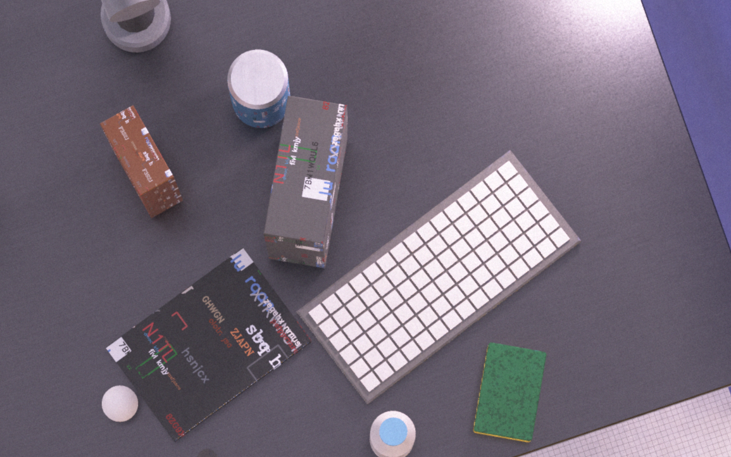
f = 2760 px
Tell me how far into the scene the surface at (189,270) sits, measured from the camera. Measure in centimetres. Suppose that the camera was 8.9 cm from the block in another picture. 309 cm
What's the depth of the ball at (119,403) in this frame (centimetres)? 303 cm
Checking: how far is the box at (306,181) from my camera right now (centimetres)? 290 cm
